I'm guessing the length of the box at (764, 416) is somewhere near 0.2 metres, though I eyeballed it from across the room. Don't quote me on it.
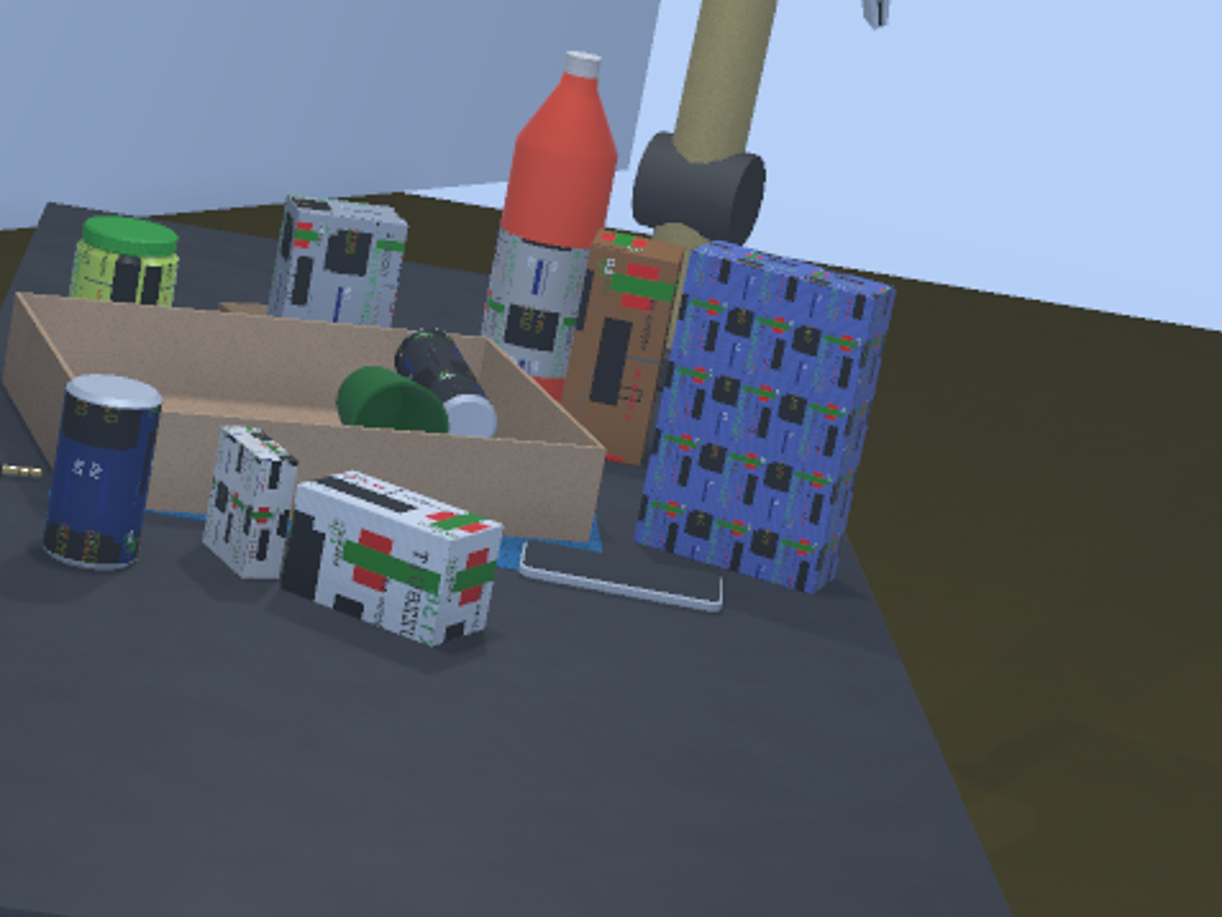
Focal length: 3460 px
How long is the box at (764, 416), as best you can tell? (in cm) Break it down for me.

Depth ≈ 261.1 cm
Opposite edges: (729, 570), (795, 262)
Span in the image = √((795 - 729)² + (570 - 262)²) = 315 px
Real span = depth · span in the image / focal length = 261.1 · 315 / 3460 = 23.8 cm
